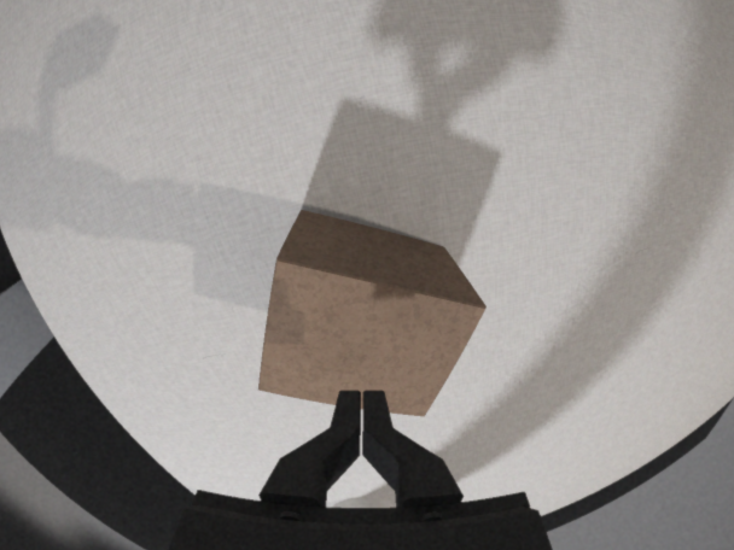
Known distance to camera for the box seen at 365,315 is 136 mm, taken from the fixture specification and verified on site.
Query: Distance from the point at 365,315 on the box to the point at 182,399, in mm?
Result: 236
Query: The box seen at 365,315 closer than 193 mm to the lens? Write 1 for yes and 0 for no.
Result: 1
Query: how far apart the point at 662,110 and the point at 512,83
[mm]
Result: 151
